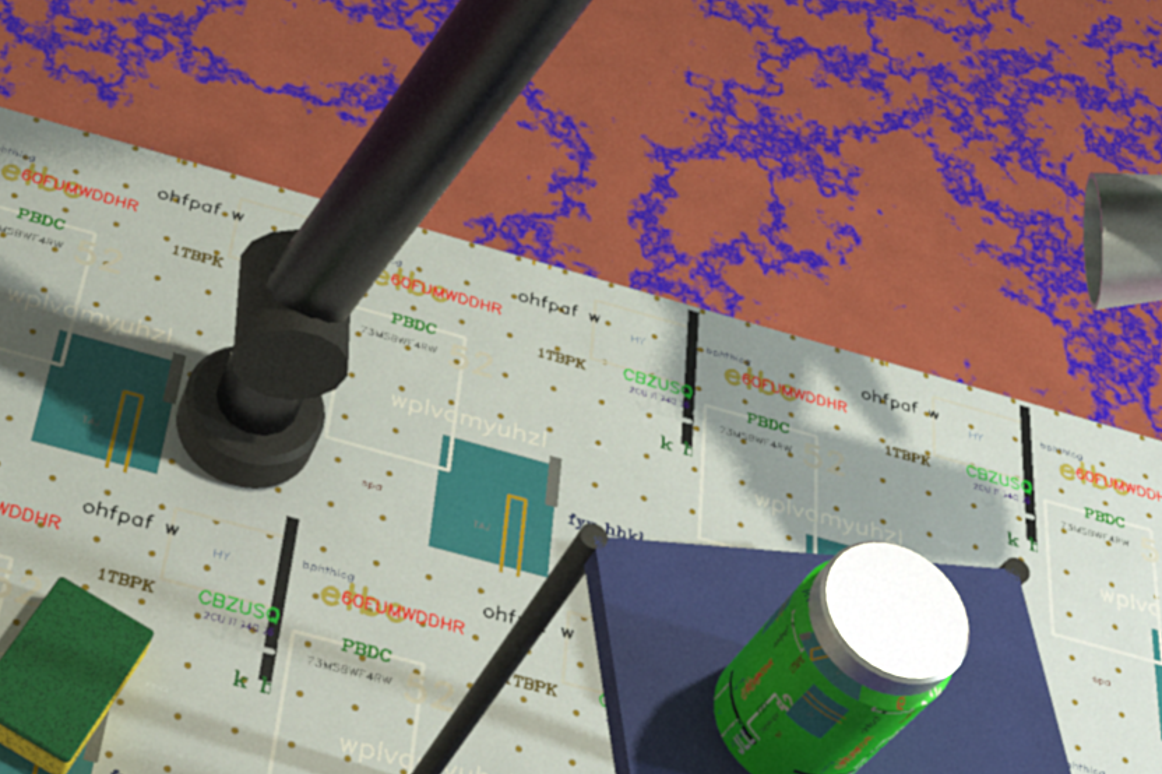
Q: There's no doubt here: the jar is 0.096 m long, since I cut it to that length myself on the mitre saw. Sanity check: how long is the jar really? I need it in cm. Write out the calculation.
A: Real size ≈ 9.6 cm, as given
So the length is 9.6 cm.
